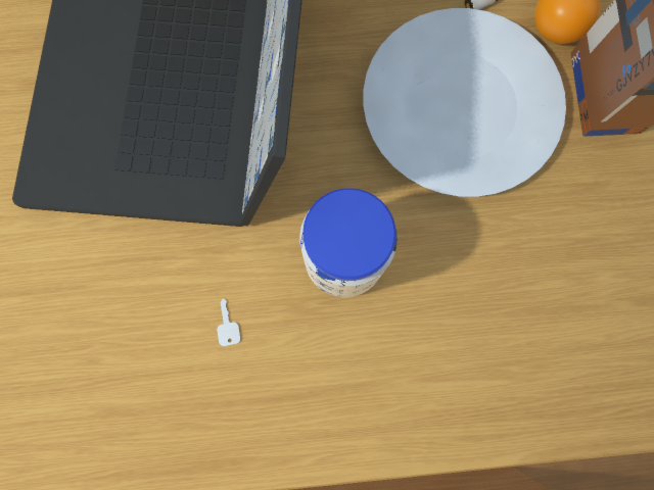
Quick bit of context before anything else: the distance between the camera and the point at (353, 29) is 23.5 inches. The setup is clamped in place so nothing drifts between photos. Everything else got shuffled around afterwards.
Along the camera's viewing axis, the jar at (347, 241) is 16.7 inches out.
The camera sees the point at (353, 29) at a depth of 23.5 inches.
